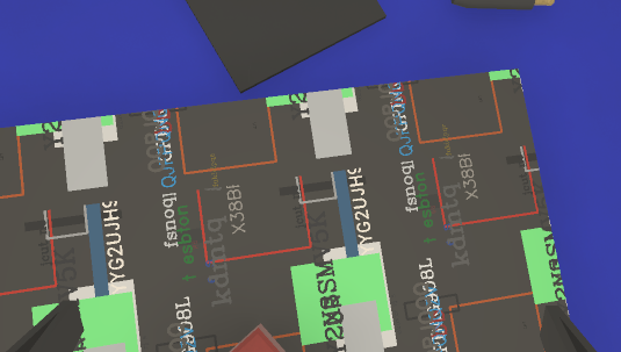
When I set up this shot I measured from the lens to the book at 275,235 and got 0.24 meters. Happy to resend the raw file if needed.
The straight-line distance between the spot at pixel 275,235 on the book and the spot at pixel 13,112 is 0.124 meters.
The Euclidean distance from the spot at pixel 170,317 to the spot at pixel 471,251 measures 0.119 meters.
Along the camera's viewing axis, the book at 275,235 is 0.24 meters out.
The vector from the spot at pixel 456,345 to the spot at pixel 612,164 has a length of 0.118 meters.
